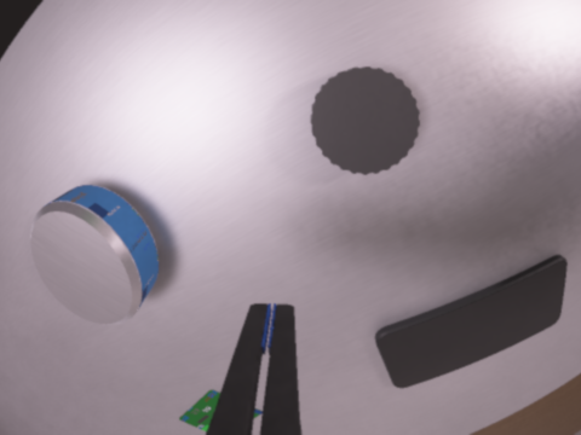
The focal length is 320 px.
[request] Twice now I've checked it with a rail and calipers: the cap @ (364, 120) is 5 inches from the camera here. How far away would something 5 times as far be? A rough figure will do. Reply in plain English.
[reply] That comes to 25 inches.
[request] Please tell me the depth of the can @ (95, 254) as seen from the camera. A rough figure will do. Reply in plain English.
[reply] 6 inches from the camera.
